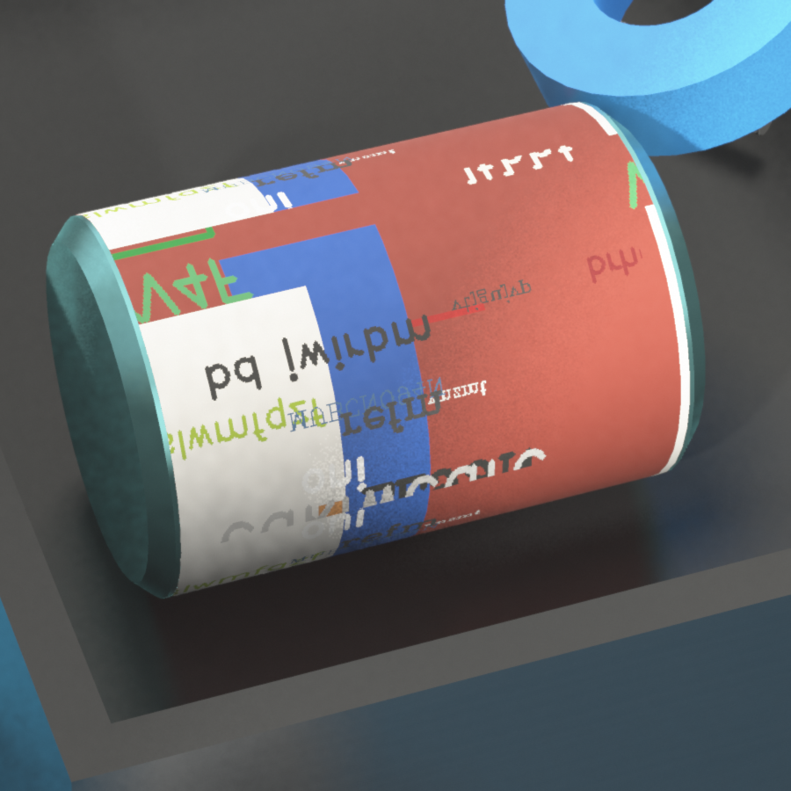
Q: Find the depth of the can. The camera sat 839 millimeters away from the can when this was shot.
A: 839 millimeters.
